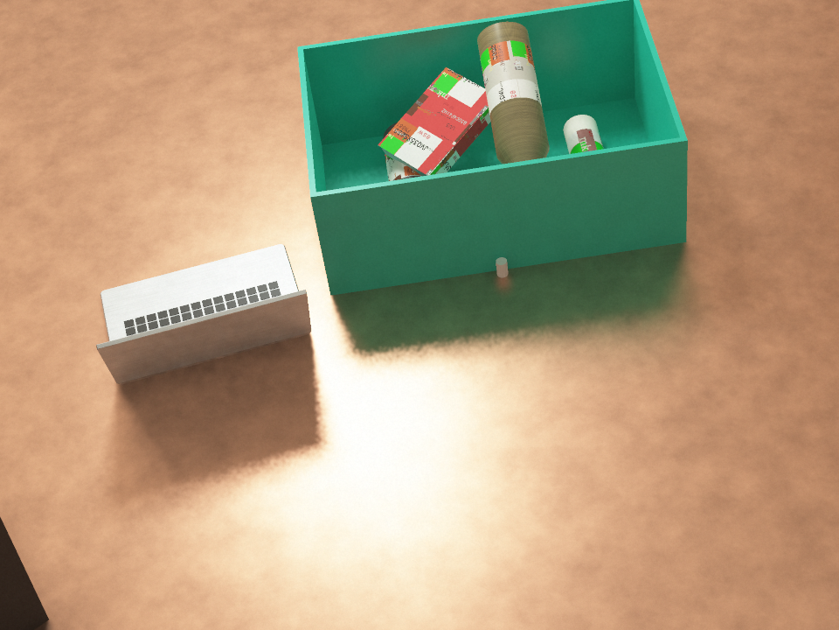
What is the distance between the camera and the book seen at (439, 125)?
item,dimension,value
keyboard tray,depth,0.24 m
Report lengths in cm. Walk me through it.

Actual size ≈ 18.7 cm
Edge pixels: (406, 165), (476, 84)
Apparent size = sqrt((476 - 406)^2 + (165 - 84)^2) = 107 px
Focal length ≈ 1650 px
Distance from the camera = focal length * actual size / apparent size = 1650 * 18.7 / 107 = 288.4 cm
